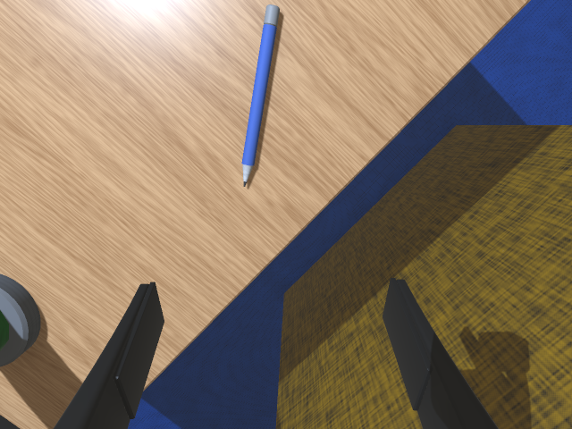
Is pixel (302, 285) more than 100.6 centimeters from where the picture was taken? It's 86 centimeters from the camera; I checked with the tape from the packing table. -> No.
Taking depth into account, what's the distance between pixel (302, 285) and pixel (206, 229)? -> 64.7 centimeters.
